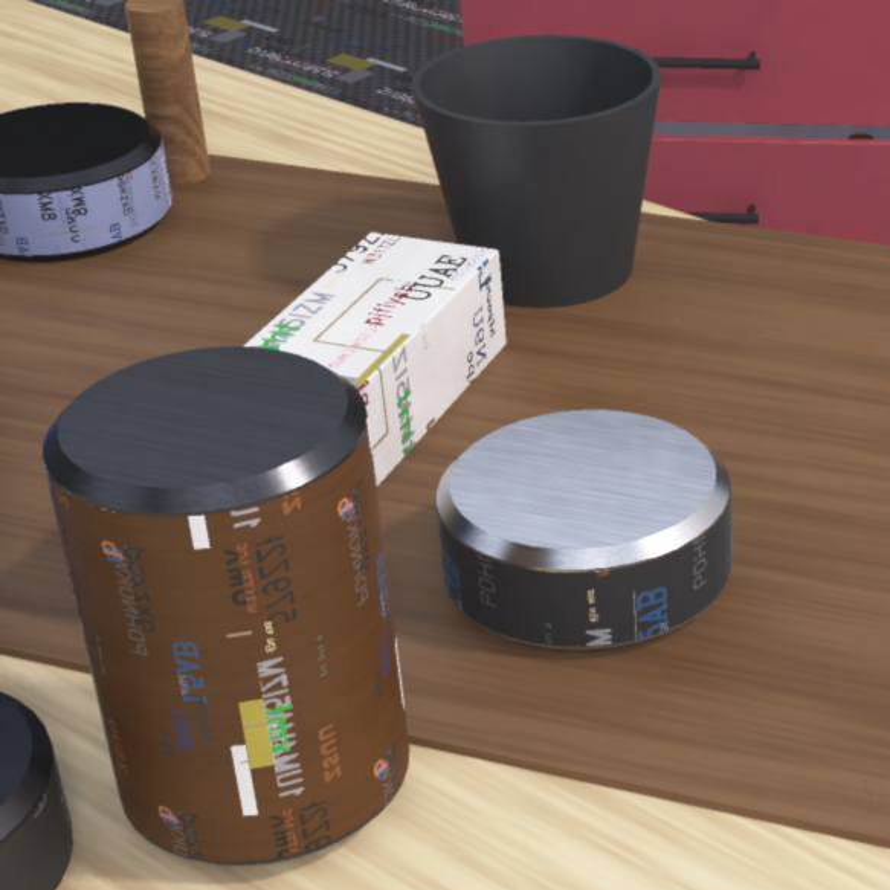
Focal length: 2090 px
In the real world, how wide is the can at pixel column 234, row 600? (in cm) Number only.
7.2
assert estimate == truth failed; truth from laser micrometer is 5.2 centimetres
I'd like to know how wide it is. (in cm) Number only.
5.2
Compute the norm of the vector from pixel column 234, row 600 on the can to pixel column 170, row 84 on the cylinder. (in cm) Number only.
32
